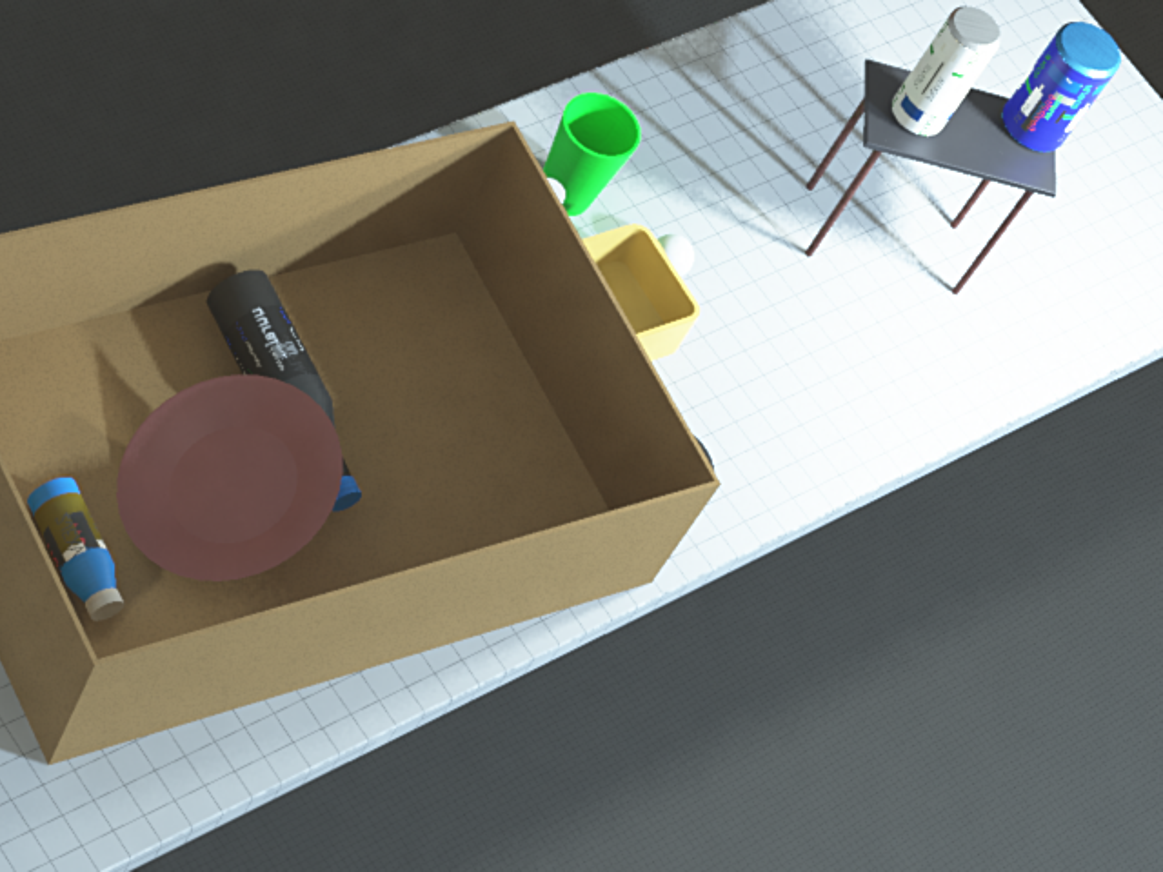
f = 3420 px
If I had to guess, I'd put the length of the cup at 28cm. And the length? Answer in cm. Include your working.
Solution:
Distance from the camera ≈ 321.9 cm
Opposite edges: (558, 180), (620, 102)
Apparent span = √((620 - 558)² + (180 - 102)²) = 100 px
Actual span = distance from the camera × apparent span / focal length = 321.9 × 100 / 3420 = 9.4 cm
